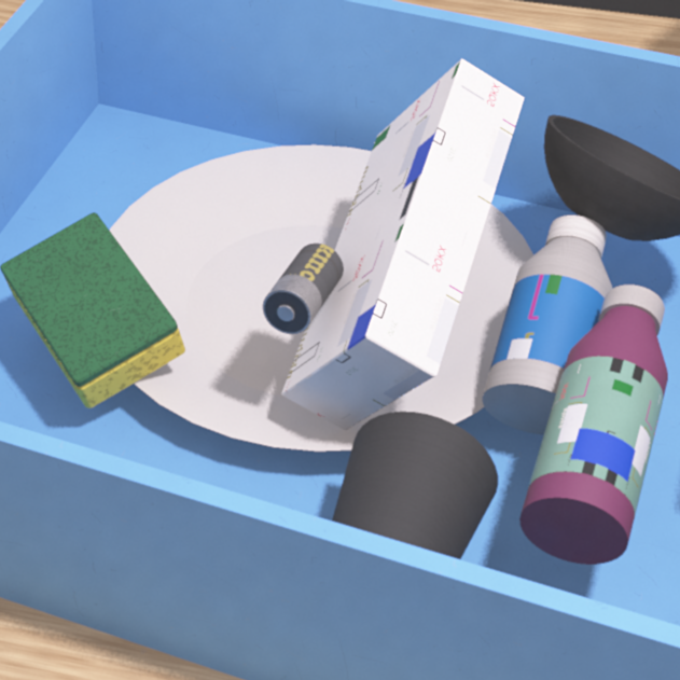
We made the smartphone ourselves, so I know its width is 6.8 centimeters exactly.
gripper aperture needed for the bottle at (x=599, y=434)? 4.7 centimeters
